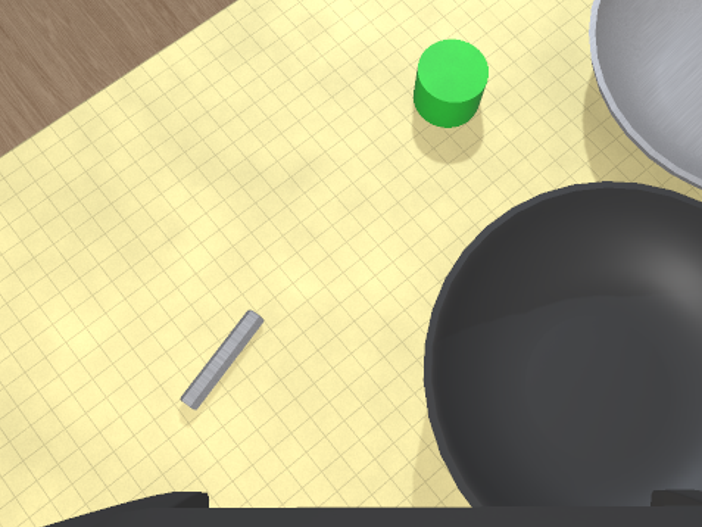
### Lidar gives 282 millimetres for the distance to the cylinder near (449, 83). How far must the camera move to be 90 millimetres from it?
192 millimetres

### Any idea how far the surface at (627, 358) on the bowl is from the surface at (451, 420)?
About 76 millimetres

